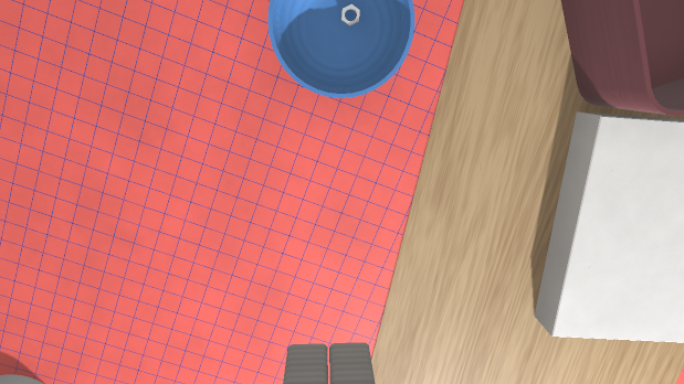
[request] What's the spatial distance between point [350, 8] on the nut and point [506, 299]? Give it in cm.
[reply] About 28.2 cm
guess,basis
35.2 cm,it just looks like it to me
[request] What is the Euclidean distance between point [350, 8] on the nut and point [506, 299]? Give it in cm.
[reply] About 28.2 cm
